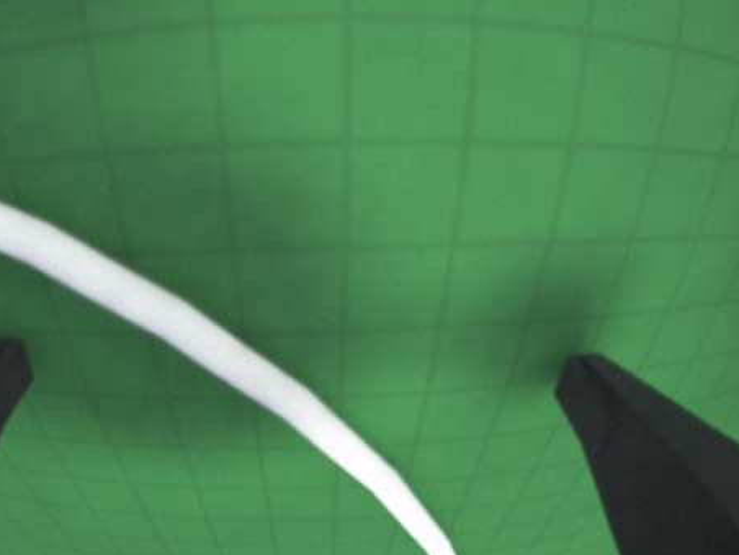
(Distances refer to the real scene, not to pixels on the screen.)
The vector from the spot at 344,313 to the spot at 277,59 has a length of 42 millimetres.
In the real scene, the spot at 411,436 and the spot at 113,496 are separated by 79 millimetres, point to point.
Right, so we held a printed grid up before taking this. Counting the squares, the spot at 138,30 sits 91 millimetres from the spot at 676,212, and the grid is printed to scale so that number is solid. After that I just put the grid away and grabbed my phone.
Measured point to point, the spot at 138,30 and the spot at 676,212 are 91 millimetres apart.
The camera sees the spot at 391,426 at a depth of 105 millimetres.
